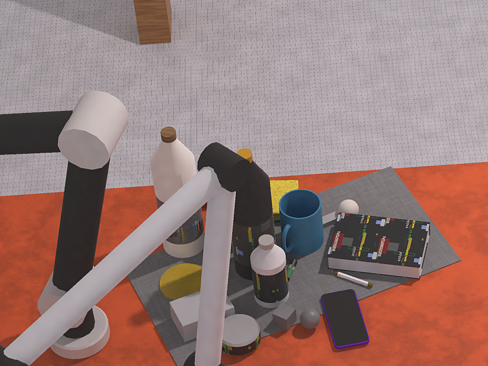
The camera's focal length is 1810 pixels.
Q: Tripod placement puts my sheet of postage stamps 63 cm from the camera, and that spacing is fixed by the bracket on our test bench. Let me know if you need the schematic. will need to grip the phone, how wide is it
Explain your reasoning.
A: Distance ~ 355.9 cm
Opposite edges: (327, 323), (361, 314)
Apparent size = sqrt((361 - 327)**2 + (323 - 314)**2) = 35 px
Real size = distance * apparent size / focal length = 355.9 * 35 / 1810 = 6.9 cm
